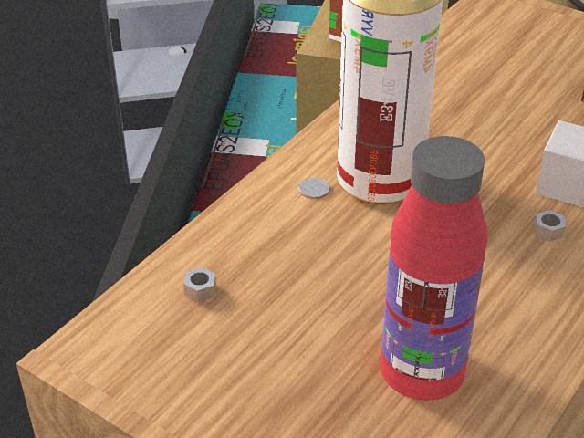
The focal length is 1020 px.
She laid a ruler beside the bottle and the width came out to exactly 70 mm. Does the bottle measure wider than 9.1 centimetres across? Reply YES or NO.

NO

